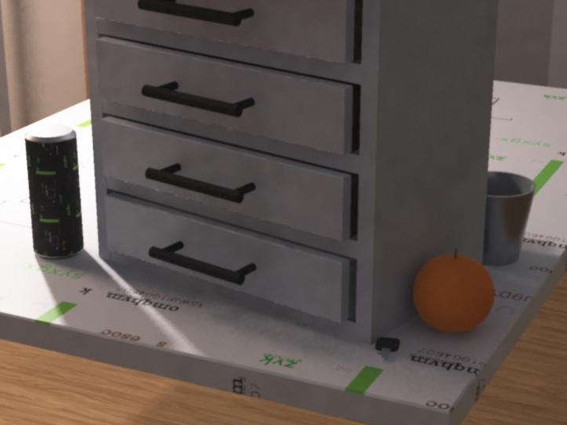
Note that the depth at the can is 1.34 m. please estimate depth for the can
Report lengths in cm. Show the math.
Depth ≈ 134.0 cm (from the question)
So the depth is 134.0 cm.
